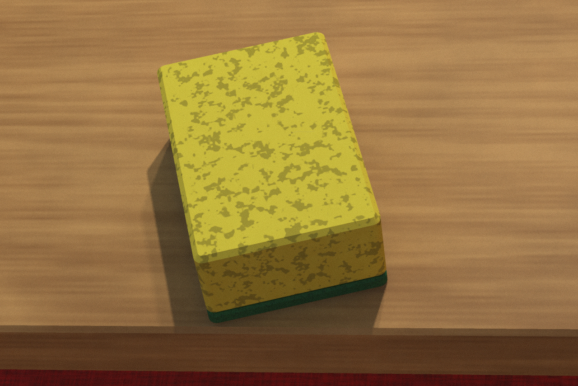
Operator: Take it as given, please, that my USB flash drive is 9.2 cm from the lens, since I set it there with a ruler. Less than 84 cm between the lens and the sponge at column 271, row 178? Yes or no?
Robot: yes
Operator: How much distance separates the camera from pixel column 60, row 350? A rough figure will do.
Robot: 64 cm
